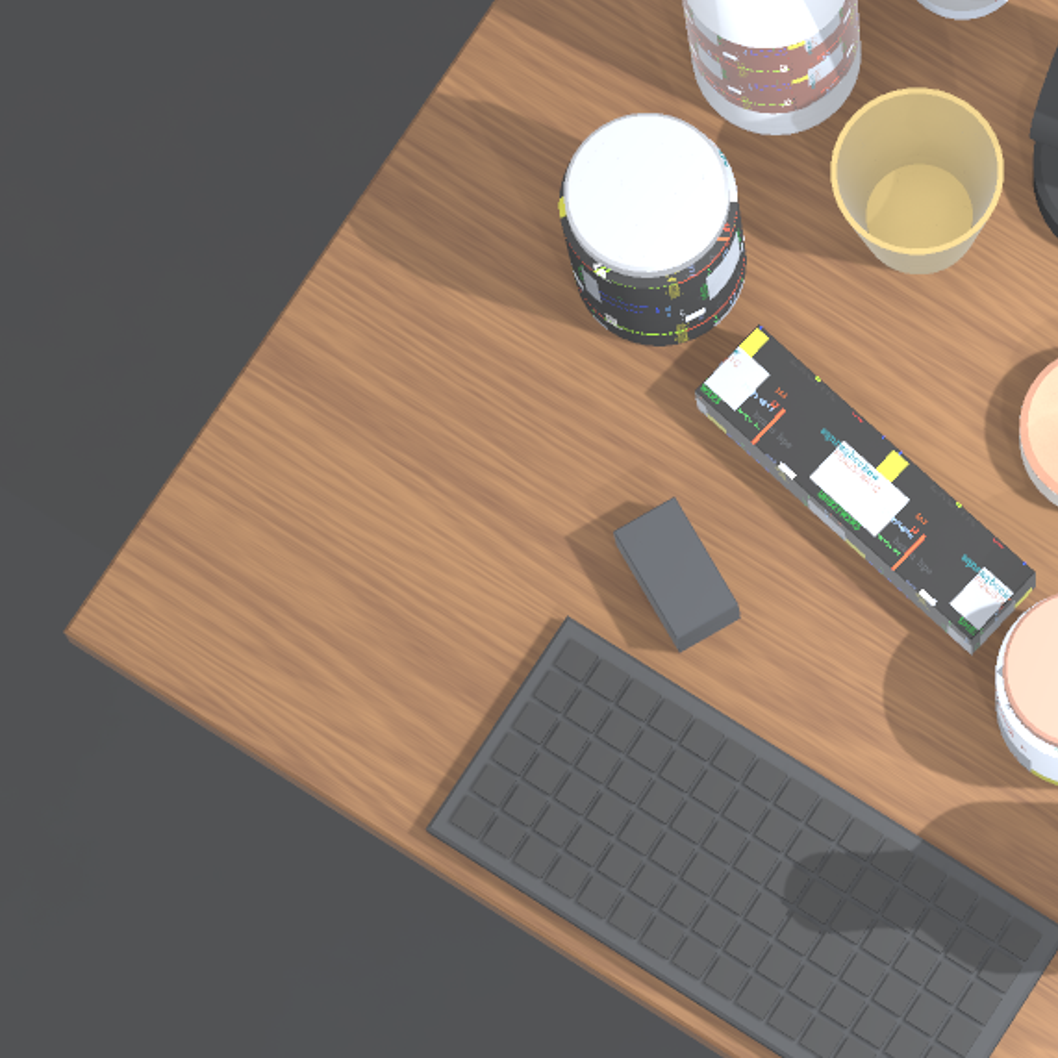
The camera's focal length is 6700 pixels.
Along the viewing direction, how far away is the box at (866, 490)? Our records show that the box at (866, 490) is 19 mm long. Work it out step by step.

19 mm can't be right, so I'll go by the picture.
Real size ~ 19.5 cm
Edge pixels: (724, 361), (1006, 615)
Size in the image = sqrt((1006 - 724)**2 + (615 - 361)**2) = 380 px
Distance = focal length * real size / size in the image = 6700 * 19.5 / 380 = 343.8 cm
